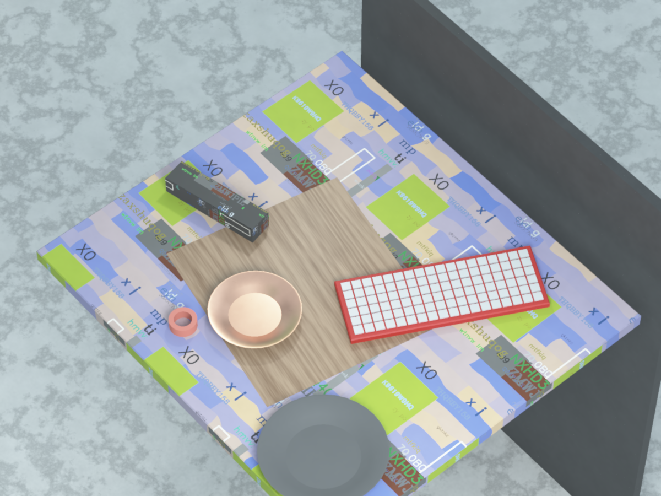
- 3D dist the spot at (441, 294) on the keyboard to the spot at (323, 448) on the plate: 0.37m
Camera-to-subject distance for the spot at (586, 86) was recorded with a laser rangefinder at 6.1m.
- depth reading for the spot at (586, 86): 6.1m
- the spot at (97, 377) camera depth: 5.63m
